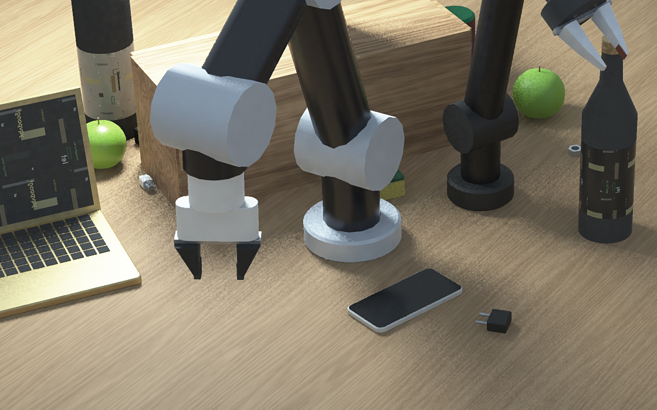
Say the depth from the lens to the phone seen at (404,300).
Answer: Along the camera's viewing axis, the phone seen at (404,300) is 8.6 ft out.
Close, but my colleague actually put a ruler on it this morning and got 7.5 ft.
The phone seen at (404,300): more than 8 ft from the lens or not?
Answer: no
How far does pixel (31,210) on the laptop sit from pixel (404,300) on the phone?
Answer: Measured point to point, pixel (404,300) on the phone and pixel (31,210) on the laptop are 1.6 ft apart.
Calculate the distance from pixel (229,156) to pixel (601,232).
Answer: The distance from pixel (229,156) to pixel (601,232) is 1.8 ft.
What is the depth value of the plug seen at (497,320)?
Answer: The camera is separated from the plug seen at (497,320) by 7.3 ft.
